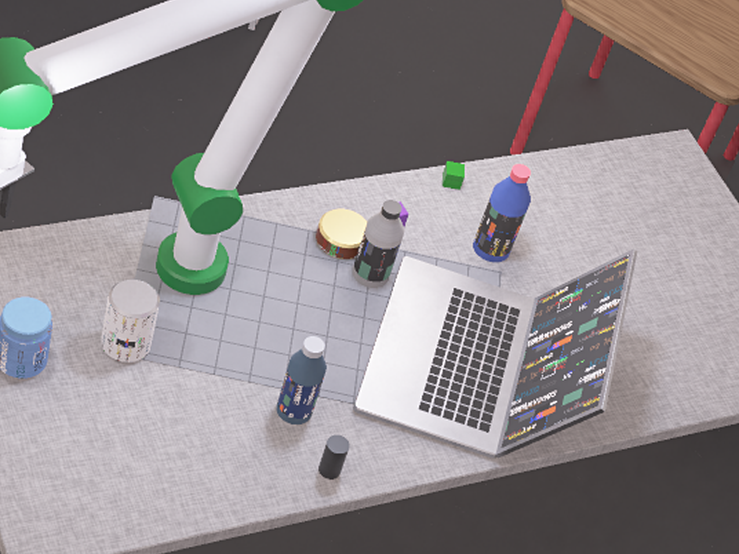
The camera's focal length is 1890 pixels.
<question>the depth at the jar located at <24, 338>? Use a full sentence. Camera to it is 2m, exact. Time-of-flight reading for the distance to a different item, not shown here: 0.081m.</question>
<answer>Seen from the camera, the jar located at <24, 338> lies at a depth of 2m.</answer>
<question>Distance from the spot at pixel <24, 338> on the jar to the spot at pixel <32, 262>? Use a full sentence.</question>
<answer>A straight line from the spot at pixel <24, 338> on the jar to the spot at pixel <32, 262> would be 0.2m long.</answer>
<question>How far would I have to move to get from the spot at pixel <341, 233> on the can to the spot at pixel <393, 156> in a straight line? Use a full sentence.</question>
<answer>Going straight from the spot at pixel <341, 233> on the can to the spot at pixel <393, 156> covers 0.9m.</answer>
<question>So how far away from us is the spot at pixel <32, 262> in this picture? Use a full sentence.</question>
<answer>Measured from the camera, the spot at pixel <32, 262> is 2.2m away.</answer>
